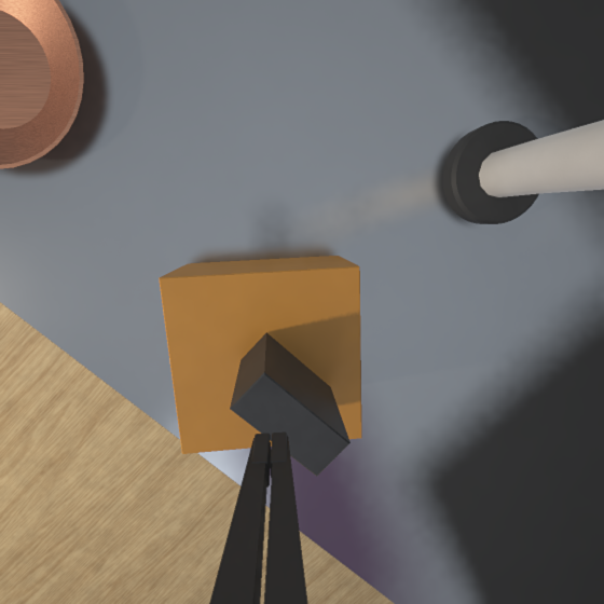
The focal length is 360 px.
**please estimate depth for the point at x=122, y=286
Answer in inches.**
13.5 inches

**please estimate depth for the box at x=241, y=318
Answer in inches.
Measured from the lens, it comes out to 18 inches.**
18 inches

